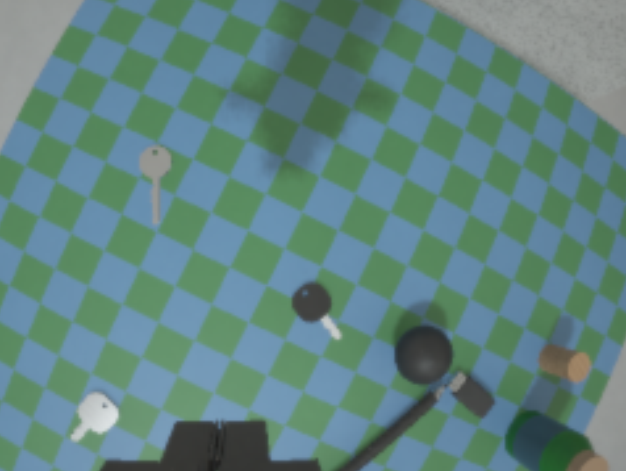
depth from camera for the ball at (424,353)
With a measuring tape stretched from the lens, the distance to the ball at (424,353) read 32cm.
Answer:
32cm.
